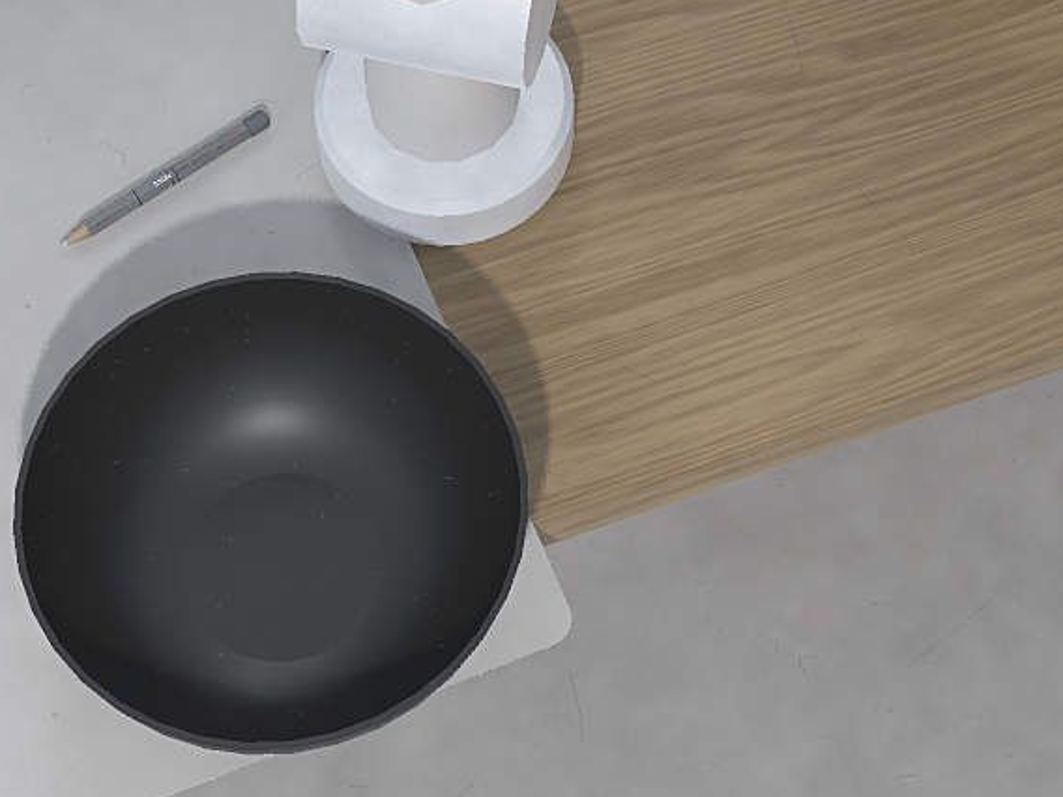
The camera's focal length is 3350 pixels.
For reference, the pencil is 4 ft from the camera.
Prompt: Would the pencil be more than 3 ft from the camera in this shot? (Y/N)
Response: Y.

